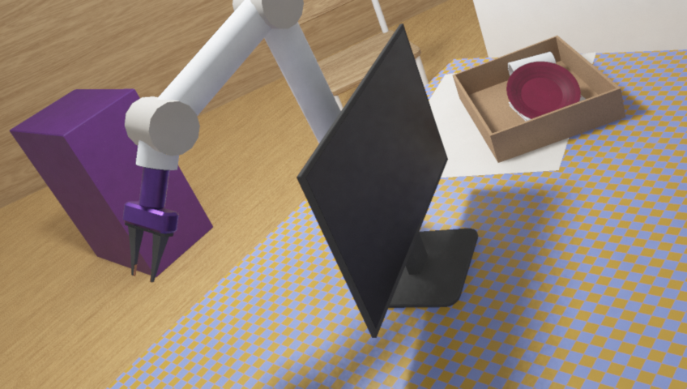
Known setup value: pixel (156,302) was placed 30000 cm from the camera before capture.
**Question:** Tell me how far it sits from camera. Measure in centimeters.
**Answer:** About 279.5 cm, going by the photo. Is 30000 cm a typo?

